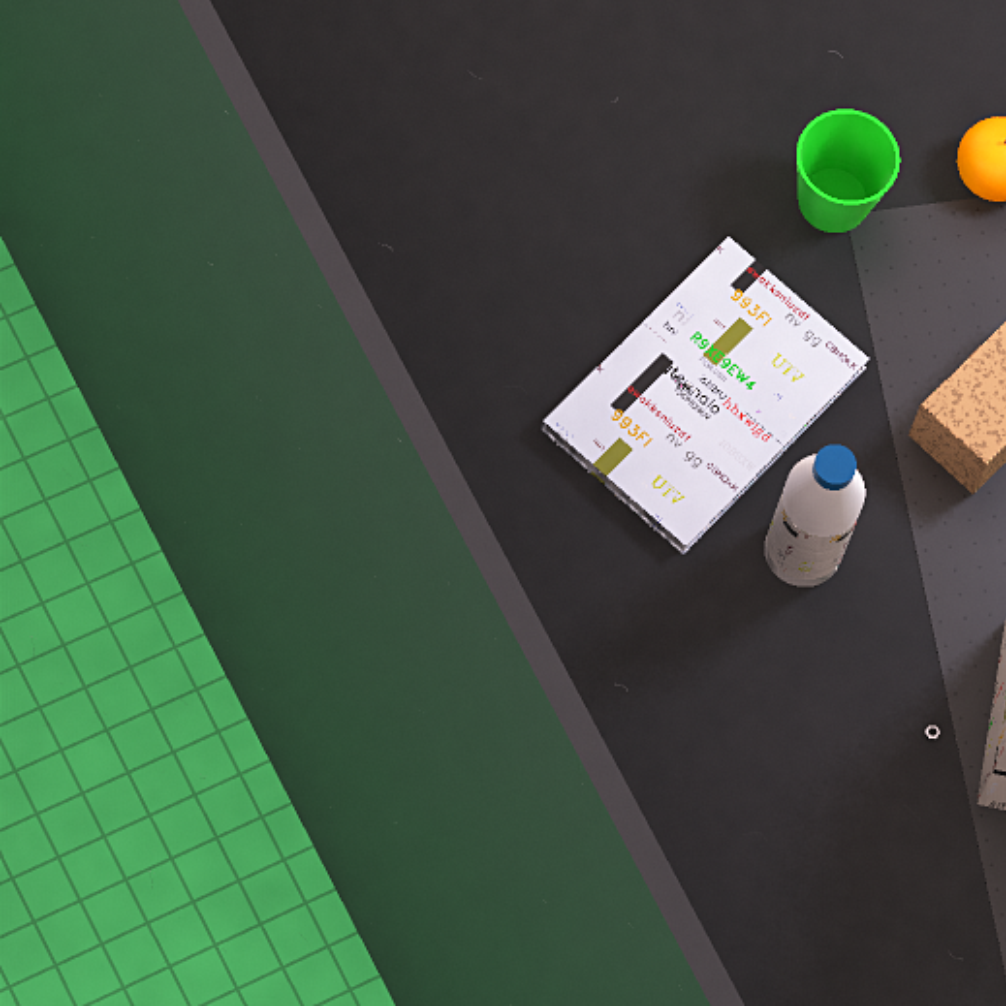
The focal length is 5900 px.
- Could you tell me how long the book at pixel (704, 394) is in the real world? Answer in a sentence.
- Along its longest axis, the book at pixel (704, 394) measures 0.21 meters.
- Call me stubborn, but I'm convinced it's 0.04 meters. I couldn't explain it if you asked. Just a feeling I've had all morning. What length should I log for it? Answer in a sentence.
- The span of the book at pixel (704, 394) along its longest direction is 0.21 meters.
